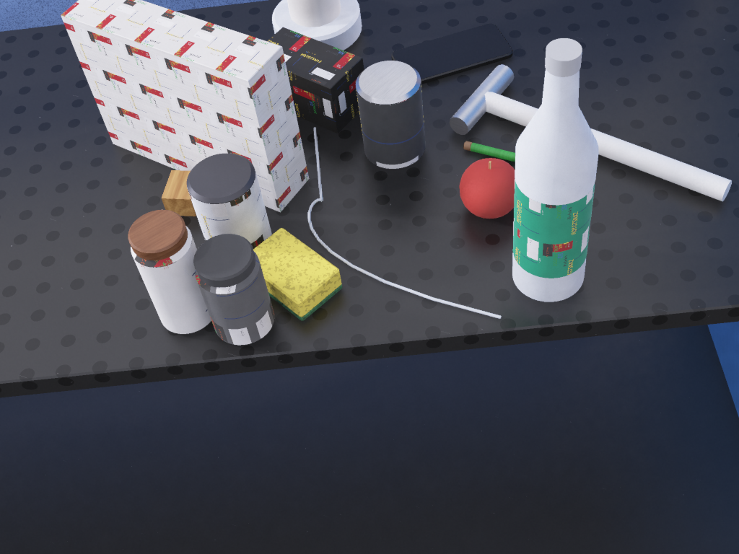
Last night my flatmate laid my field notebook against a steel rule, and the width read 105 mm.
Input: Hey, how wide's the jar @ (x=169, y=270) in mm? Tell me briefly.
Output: It measures about 53 mm.
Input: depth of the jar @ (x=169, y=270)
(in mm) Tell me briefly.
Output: I'd estimate 974 mm.
